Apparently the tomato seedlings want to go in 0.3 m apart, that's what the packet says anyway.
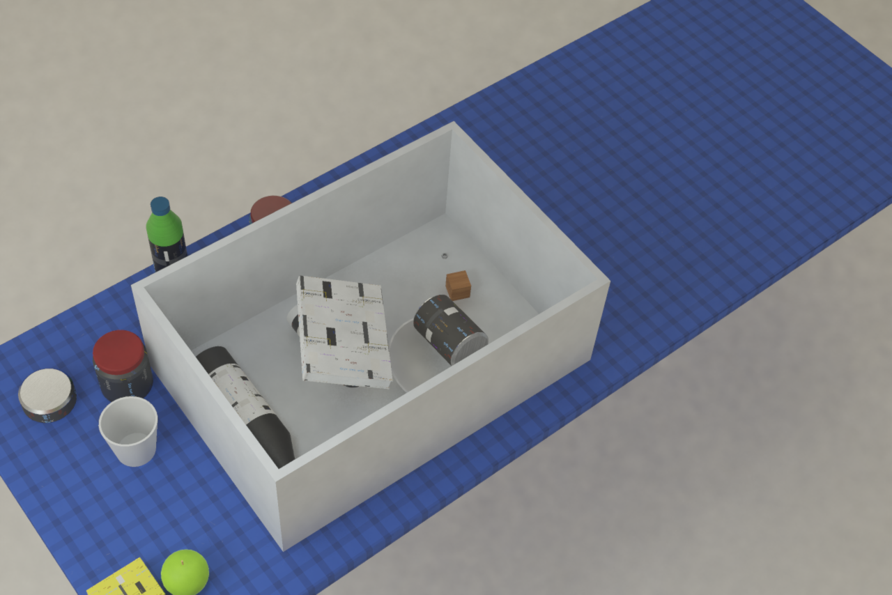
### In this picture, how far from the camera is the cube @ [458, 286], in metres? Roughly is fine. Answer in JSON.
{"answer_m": 2.2}

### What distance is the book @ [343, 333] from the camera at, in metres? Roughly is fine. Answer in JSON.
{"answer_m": 2}

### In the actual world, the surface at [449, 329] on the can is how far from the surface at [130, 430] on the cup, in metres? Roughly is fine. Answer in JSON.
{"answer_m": 0.5}

